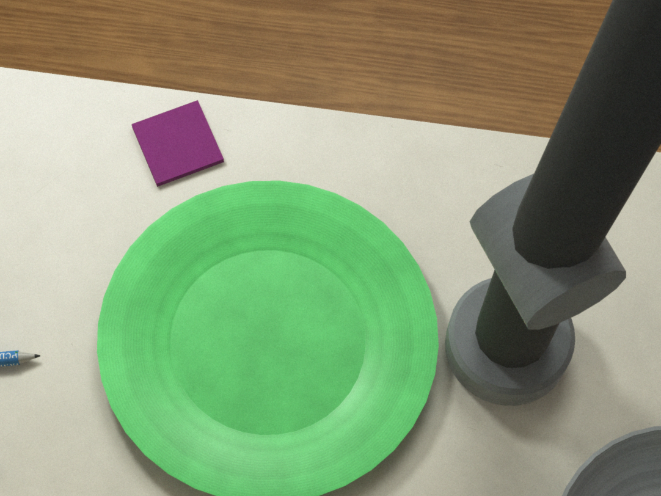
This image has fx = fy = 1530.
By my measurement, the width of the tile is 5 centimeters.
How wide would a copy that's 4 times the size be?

That would be 20 centimeters.

